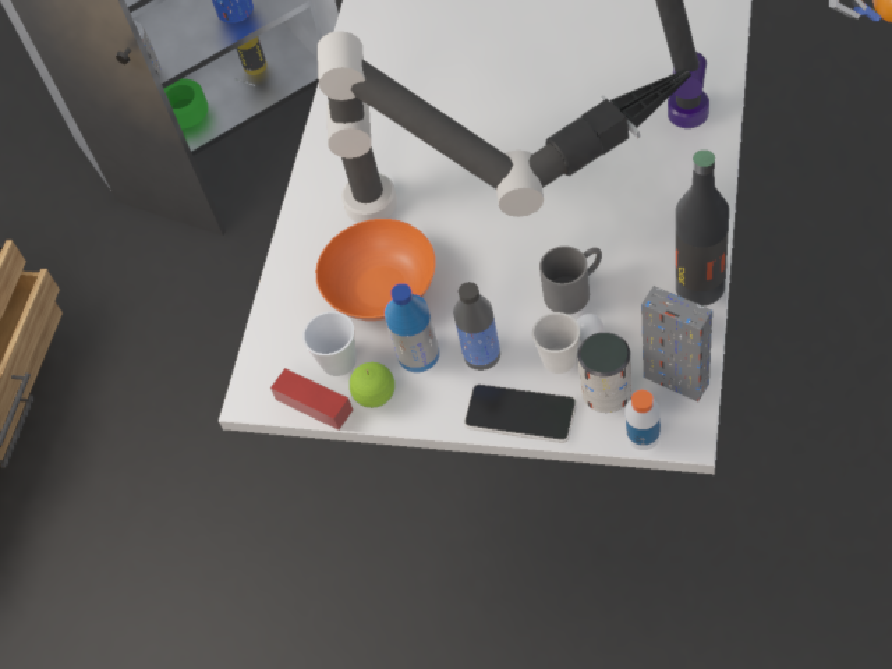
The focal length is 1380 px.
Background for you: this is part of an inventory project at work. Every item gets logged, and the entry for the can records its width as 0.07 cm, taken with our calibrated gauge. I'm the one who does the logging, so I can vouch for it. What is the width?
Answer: Roughly 0.07 m. The 0.07 cm figure must have the wrong number or unit.
